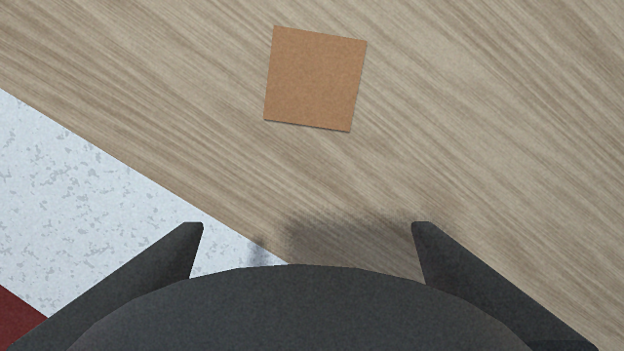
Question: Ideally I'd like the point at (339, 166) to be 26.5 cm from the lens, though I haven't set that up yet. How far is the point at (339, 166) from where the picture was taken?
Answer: The camera is separated from the point at (339, 166) by 22 cm.

